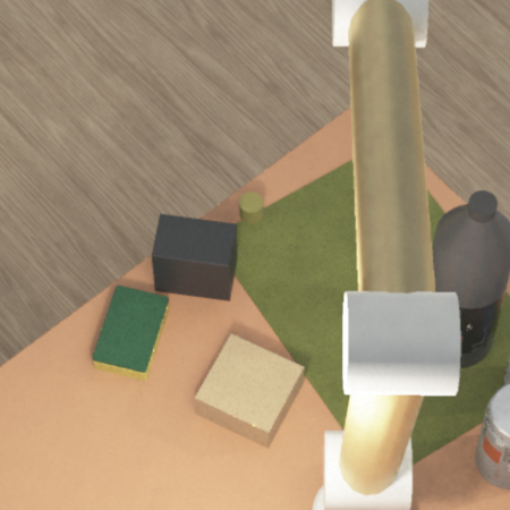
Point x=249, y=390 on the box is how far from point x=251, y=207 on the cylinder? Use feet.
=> 0.8 ft
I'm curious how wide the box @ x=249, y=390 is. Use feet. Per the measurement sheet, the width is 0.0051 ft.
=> That 0.0051 ft doesn't fit this picture. I'd estimate 0.3 ft.
